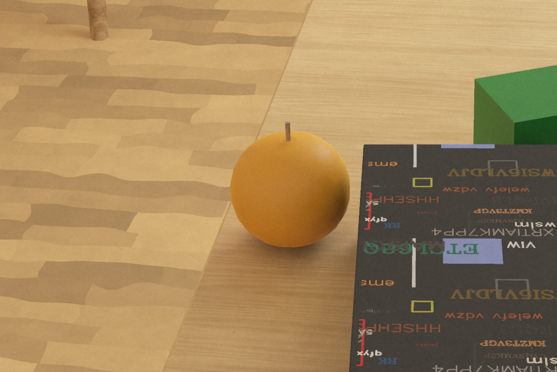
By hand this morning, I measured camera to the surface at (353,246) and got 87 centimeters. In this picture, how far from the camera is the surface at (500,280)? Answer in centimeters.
about 74.3 centimeters

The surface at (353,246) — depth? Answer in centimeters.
87 centimeters

